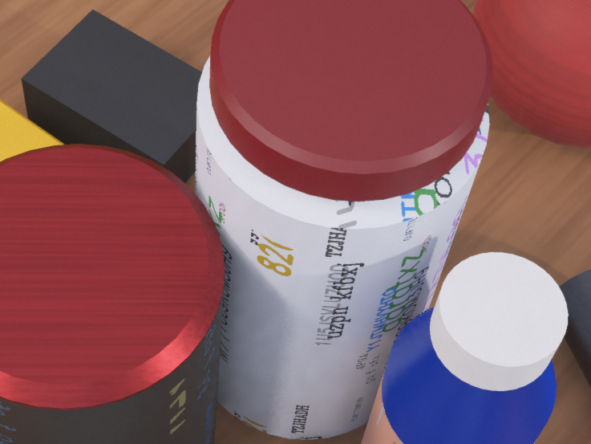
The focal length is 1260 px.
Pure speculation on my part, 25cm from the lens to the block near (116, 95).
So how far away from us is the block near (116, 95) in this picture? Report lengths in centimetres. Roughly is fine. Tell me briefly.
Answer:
Roughly 43cm.
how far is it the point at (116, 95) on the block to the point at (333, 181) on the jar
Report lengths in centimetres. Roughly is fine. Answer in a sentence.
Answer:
It comes to 18cm.
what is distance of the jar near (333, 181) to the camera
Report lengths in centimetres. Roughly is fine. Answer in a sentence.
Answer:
It's about 28cm away.
